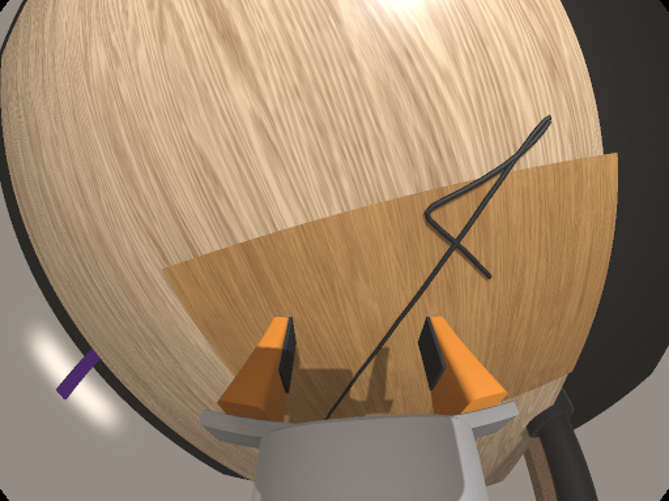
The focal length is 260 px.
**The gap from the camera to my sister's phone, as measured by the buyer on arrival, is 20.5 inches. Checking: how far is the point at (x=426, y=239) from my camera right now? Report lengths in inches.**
6.1 inches

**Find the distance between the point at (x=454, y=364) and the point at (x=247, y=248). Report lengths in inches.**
5.8 inches

